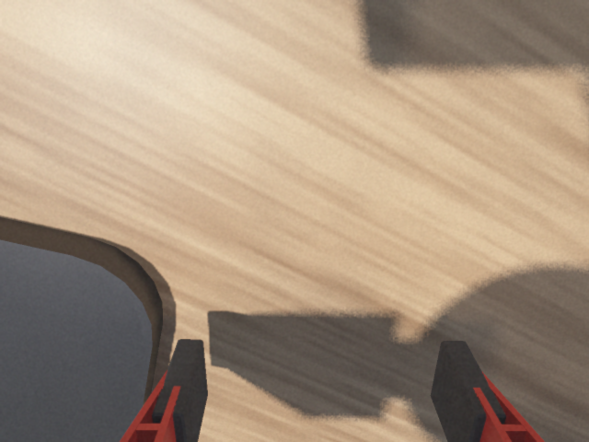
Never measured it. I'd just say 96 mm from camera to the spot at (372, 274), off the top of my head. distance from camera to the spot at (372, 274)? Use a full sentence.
The z-distance from the camera to the spot at (372, 274) is 126 mm.
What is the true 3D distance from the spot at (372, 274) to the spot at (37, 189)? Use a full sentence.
The vector from the spot at (372, 274) to the spot at (37, 189) has a length of 94 mm.
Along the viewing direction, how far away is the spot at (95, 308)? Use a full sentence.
The spot at (95, 308) is at a depth of 127 mm.
